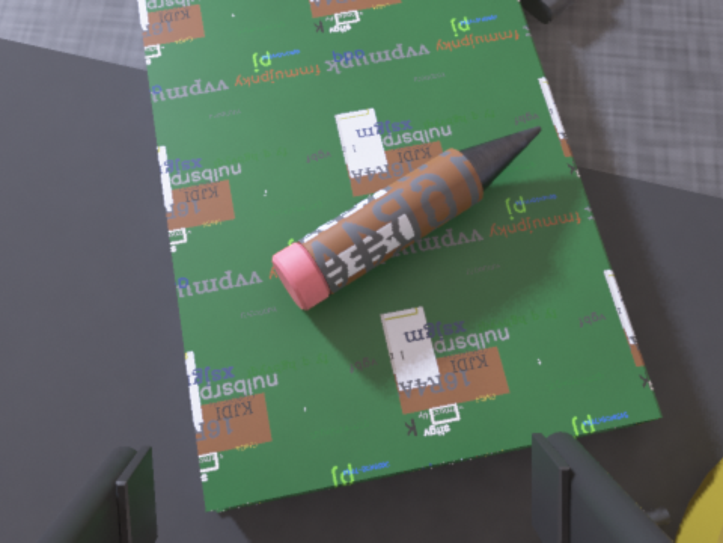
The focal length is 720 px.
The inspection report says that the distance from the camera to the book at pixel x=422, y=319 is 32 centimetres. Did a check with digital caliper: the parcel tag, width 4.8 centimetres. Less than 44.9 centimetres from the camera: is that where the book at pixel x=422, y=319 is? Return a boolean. true
